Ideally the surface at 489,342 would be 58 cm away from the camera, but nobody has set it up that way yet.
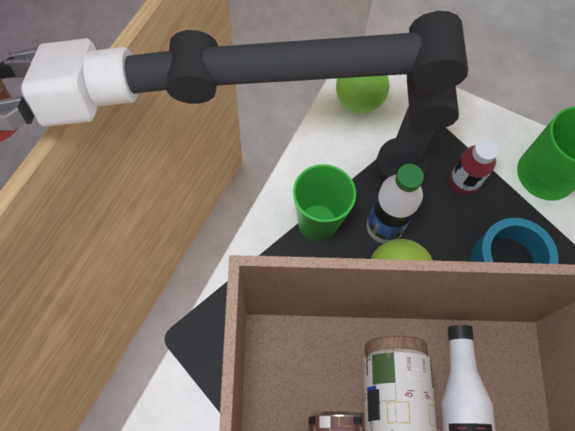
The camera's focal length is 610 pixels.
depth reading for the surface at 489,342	79.3 cm
